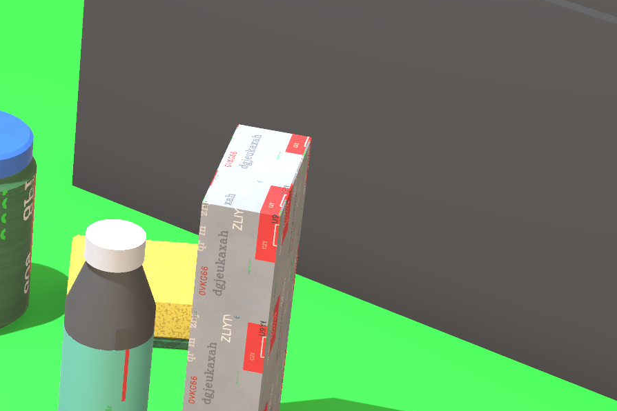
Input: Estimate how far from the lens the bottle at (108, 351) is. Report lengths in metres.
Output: 1.27 m
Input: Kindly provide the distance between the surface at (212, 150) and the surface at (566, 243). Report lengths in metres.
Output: 0.23 m
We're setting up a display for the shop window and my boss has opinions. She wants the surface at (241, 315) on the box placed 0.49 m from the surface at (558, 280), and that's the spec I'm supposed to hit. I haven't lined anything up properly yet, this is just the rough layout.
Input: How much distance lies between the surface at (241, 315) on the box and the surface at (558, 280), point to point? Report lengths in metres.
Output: 0.24 m
